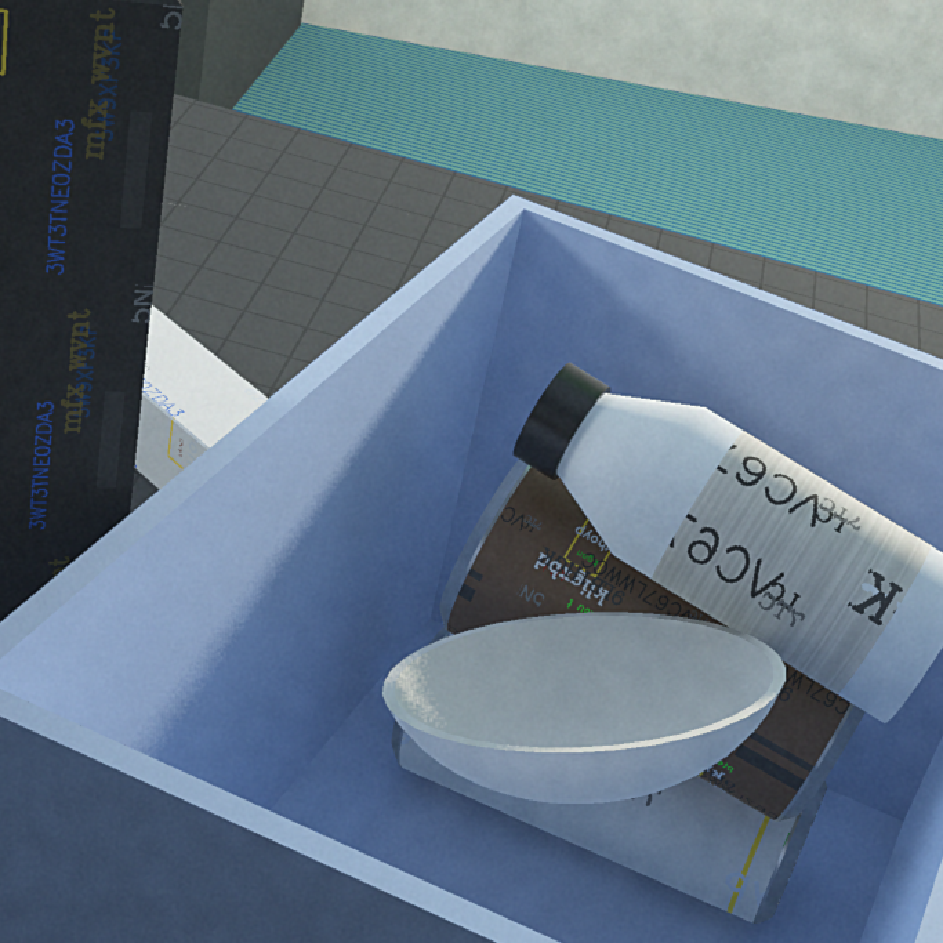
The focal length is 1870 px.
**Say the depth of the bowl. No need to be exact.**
approximately 52 cm

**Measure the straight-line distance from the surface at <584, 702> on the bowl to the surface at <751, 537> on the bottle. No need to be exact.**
approximately 7 cm

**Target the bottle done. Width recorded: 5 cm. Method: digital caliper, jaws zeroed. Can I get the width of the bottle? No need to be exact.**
5 cm

